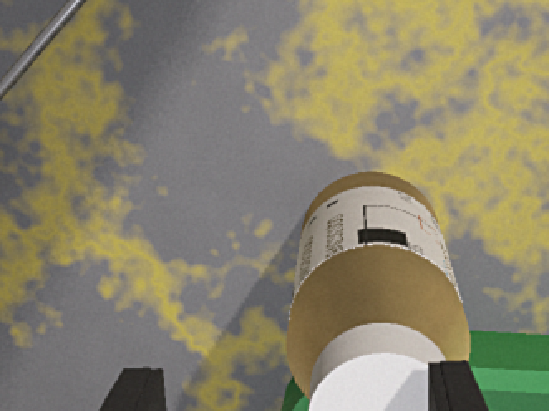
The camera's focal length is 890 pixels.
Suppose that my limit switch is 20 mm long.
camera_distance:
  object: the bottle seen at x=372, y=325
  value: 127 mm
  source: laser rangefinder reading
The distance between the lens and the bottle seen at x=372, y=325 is 127 mm.
